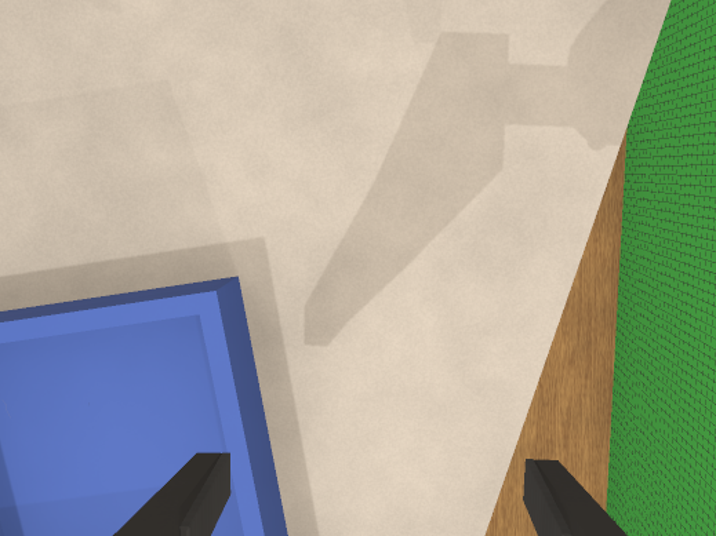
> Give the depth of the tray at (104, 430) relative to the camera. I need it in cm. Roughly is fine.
18 centimeters
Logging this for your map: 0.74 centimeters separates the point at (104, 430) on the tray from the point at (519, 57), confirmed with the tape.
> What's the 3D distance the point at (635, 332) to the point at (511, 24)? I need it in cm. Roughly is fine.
67 centimeters
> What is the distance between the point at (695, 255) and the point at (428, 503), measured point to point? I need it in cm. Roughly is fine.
52 centimeters
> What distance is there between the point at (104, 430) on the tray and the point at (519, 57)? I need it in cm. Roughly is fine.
Roughly 17 centimeters. The 0.74 centimeters figure must have the wrong number or unit.
